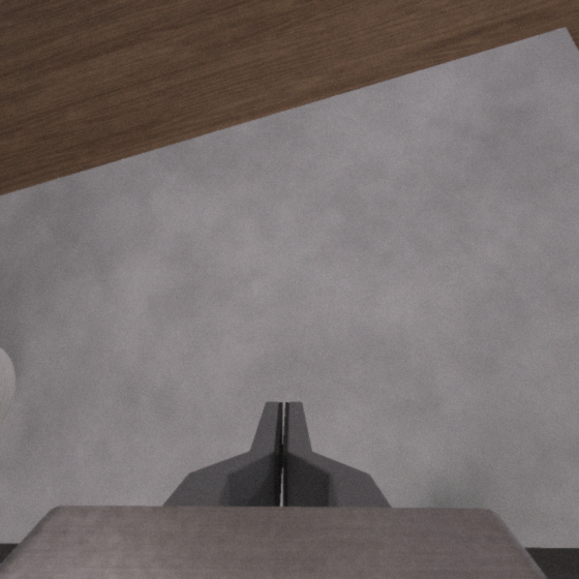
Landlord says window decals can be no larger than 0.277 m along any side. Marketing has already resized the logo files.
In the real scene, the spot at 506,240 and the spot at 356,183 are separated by 0.122 m, point to point.
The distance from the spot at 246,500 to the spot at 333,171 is 0.27 m.
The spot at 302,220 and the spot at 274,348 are 0.108 m apart.
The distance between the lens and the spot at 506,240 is 0.268 m.
